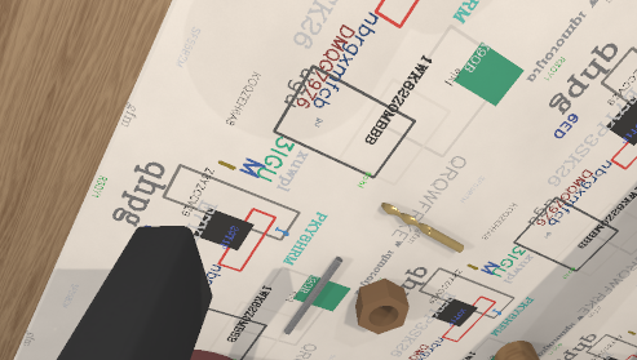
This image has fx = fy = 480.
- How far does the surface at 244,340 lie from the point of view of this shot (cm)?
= 35.2
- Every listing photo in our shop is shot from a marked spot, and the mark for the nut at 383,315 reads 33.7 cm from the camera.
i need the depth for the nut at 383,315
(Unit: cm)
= 33.7
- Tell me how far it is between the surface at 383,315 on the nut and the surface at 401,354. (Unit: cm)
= 6
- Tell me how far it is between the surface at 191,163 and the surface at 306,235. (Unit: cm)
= 8.3
